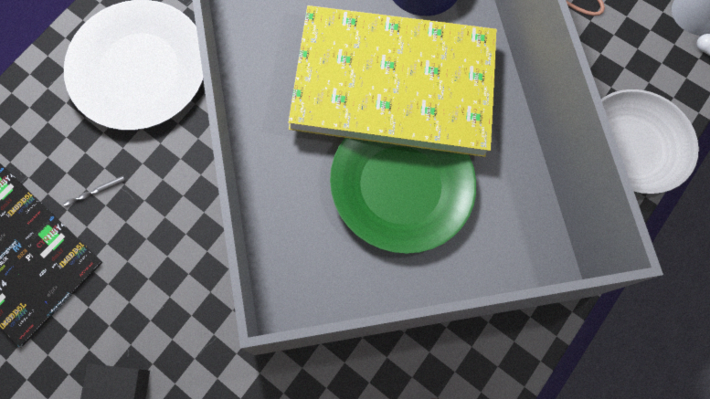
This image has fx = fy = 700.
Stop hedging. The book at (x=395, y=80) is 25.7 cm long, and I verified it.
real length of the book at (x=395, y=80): 25.7 cm
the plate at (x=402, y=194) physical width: 18 cm
